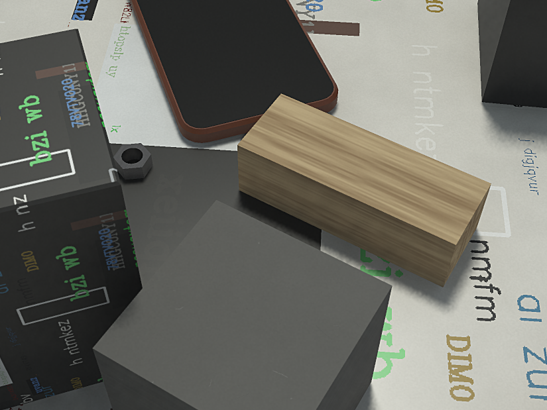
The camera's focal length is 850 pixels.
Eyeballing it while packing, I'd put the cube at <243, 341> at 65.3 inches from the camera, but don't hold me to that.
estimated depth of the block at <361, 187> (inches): 11.8
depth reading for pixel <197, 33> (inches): 14.8
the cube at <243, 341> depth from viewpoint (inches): 8.8
